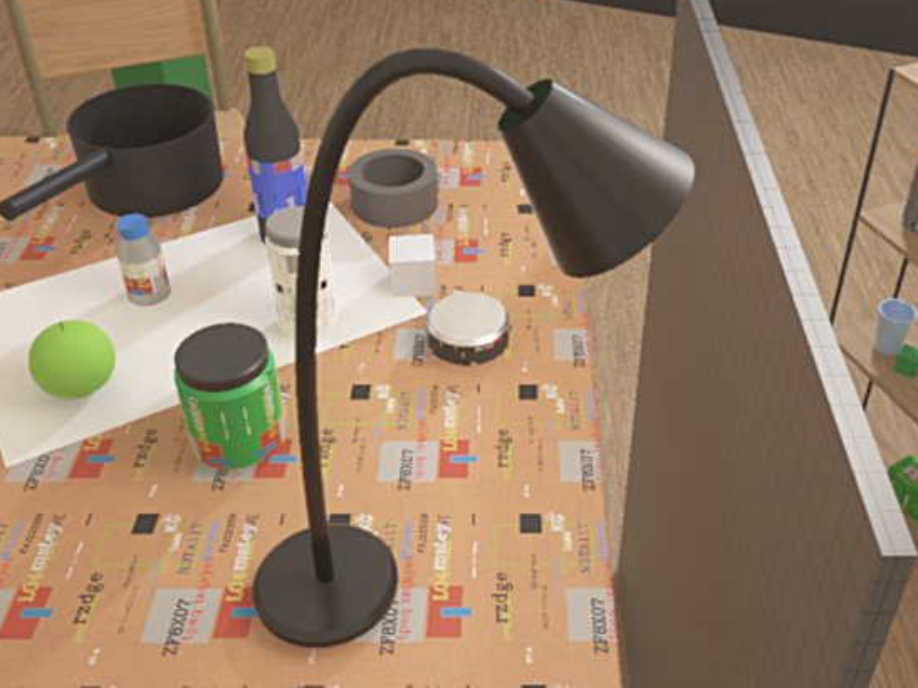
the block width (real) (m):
0.046
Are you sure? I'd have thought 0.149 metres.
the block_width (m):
0.046
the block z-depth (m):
1.129
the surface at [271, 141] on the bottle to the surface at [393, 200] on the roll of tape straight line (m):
0.165
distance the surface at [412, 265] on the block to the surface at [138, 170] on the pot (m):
0.36
